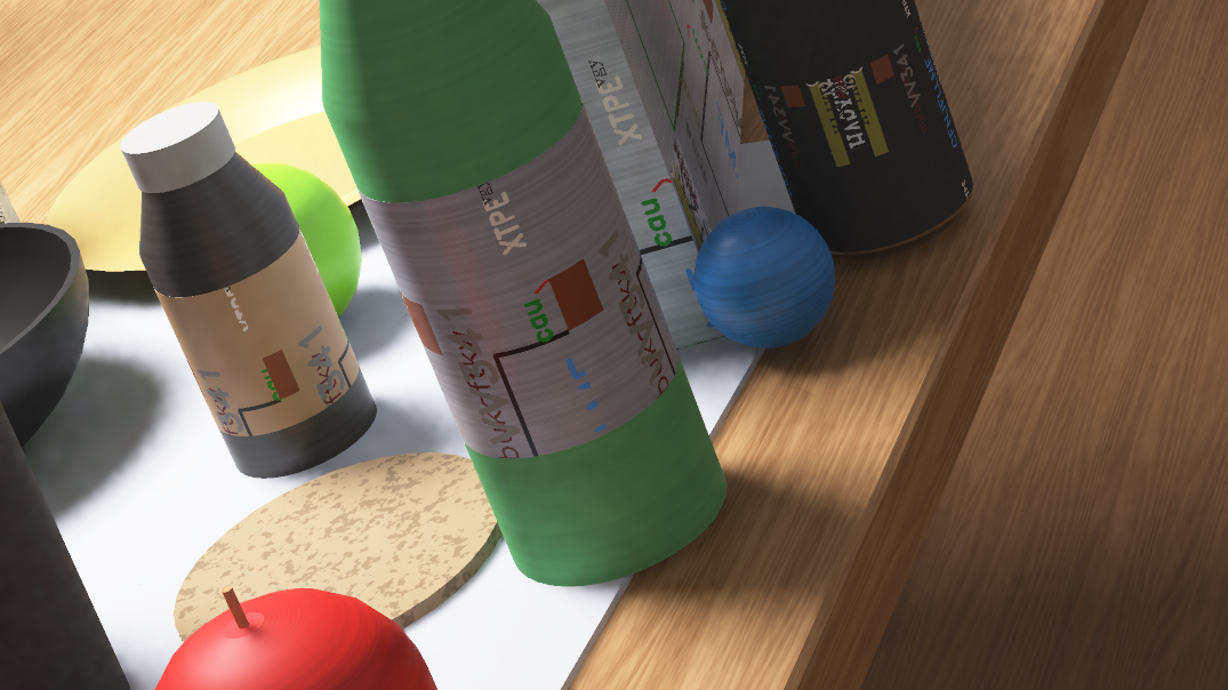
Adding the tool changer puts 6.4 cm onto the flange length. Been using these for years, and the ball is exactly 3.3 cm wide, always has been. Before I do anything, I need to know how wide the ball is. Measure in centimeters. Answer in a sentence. For the ball, the width is 3.3 cm.
